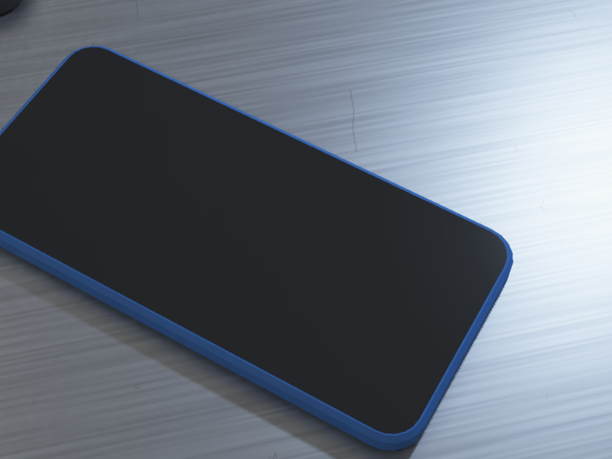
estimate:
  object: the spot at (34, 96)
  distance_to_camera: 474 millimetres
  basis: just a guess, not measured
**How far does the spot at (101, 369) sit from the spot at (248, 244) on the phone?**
Looks like 53 millimetres.

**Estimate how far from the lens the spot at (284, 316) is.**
The camera is 324 millimetres from the spot at (284, 316).

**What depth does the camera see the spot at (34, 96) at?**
Approximately 362 millimetres.

